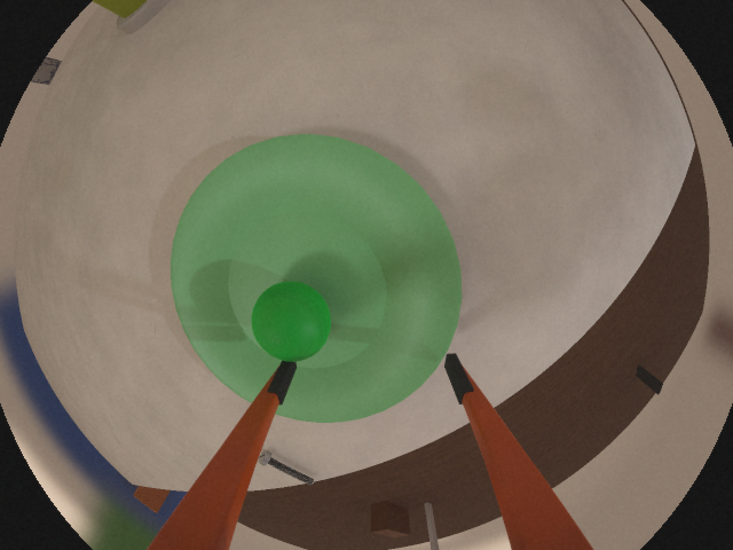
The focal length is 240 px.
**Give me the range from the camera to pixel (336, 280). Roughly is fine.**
12 cm

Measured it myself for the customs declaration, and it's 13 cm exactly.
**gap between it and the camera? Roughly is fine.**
13 cm

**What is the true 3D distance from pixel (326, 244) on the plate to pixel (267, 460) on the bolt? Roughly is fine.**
21 cm

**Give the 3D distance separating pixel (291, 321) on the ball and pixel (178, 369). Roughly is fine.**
16 cm

